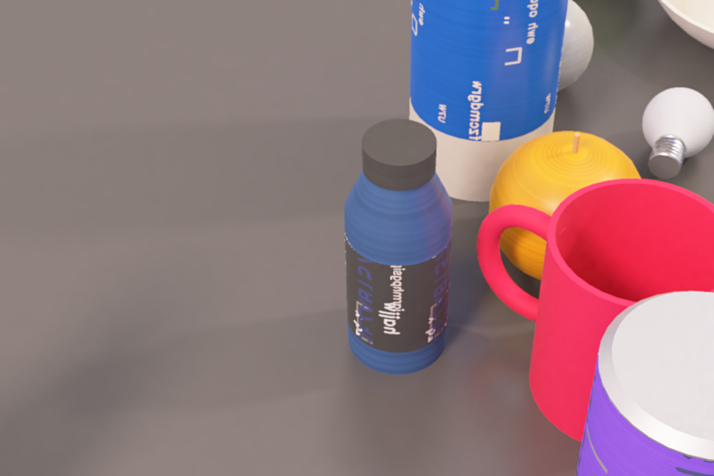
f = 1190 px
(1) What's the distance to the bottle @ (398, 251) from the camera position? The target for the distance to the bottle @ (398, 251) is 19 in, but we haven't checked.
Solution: 19.1 in
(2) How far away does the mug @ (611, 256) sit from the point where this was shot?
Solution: 20.7 in
